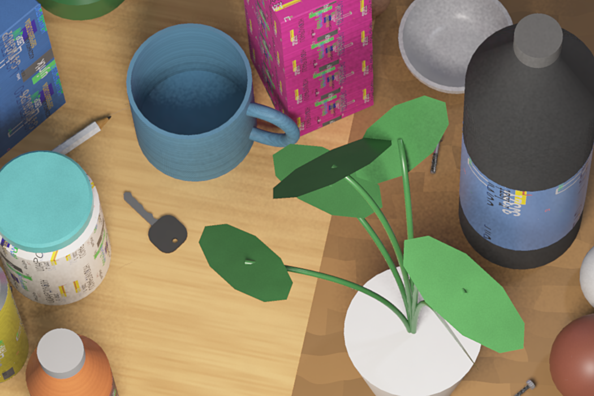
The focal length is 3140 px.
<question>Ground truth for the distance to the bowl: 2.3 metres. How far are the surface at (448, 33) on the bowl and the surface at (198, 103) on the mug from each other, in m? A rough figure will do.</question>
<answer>0.2 metres</answer>
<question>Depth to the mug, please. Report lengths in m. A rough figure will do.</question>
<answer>2.3 metres</answer>
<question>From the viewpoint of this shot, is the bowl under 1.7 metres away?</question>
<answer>nope</answer>
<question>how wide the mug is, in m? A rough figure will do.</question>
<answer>0.1 metres</answer>
